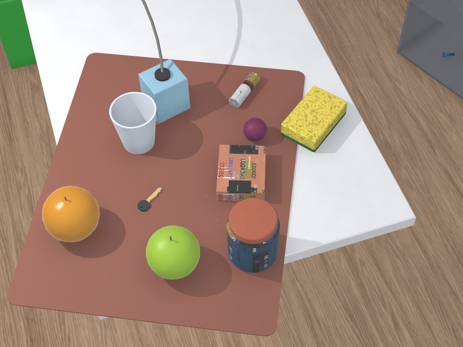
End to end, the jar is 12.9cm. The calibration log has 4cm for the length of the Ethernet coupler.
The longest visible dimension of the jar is 12.9cm.
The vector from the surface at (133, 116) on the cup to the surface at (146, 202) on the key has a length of 17.6cm.
